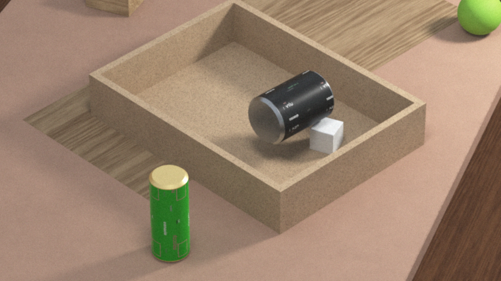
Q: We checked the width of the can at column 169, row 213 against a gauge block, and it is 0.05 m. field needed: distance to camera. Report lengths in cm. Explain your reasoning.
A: Real size = 5.0 cm (as stated)
Edge pixels: (150, 214), (188, 212)
Size in pixels = √((188 − 150)² + (214 − 212)²) = 38 px
Focal length ≈ 2210 px
Distance = focal length × real size ÷ size in pixels = 2210 × 5.0 ÷ 38 = 290.8 cm
